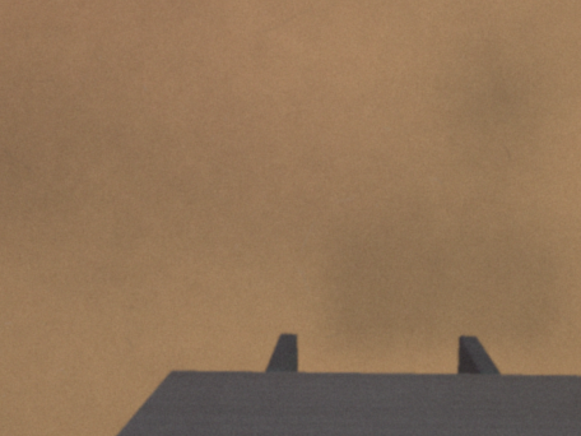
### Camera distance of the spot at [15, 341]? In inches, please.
10.5

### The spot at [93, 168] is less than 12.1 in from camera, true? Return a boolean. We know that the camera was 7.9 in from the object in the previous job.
true

